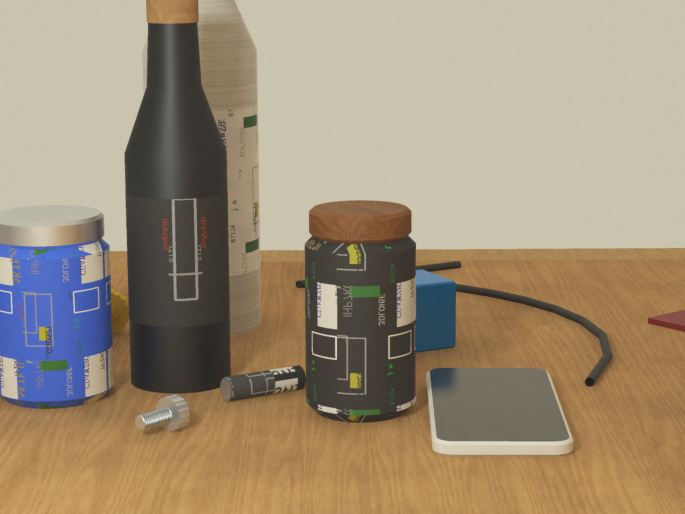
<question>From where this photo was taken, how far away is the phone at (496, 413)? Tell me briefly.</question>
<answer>Close to 96.3 centimetres.</answer>
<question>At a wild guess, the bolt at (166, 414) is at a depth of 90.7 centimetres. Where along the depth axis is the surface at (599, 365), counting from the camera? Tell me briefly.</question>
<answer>Roughly 107.3 centimetres from the viewpoint.</answer>
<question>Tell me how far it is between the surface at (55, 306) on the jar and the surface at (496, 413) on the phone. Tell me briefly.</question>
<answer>Around 25.2 centimetres, point to point.</answer>
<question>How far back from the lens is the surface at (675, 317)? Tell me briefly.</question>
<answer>120.2 centimetres.</answer>
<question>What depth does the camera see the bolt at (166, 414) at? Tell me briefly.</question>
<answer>Roughly 95.4 centimetres.</answer>
